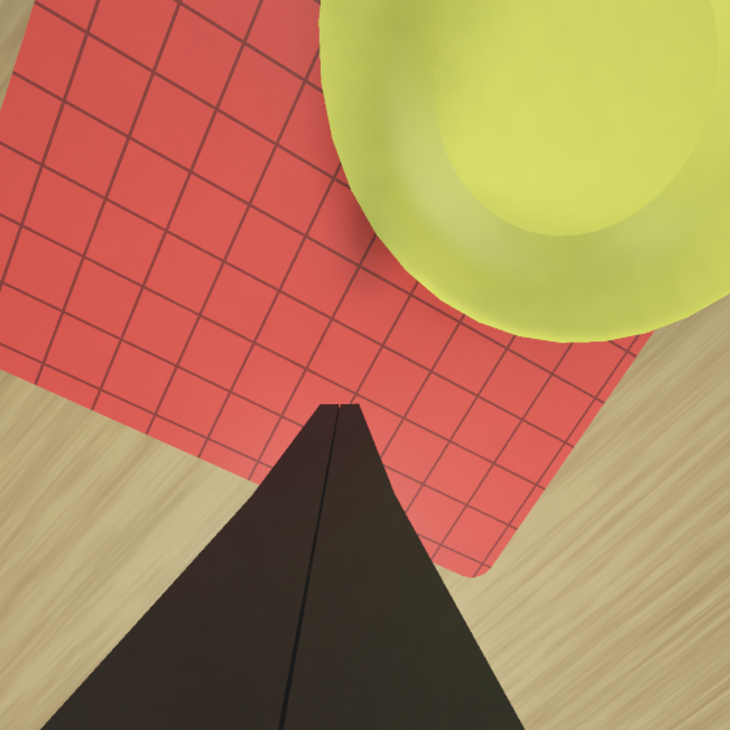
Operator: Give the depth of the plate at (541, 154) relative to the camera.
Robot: 14.7 centimeters
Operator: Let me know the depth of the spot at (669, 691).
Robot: 21.7 centimeters
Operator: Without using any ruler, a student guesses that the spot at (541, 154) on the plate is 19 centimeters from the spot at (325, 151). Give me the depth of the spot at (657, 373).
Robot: 17.4 centimeters
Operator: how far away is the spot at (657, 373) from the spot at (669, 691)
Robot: 19.8 centimeters
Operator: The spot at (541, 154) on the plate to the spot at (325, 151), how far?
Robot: 8.7 centimeters
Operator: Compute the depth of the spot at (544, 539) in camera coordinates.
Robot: 19.1 centimeters
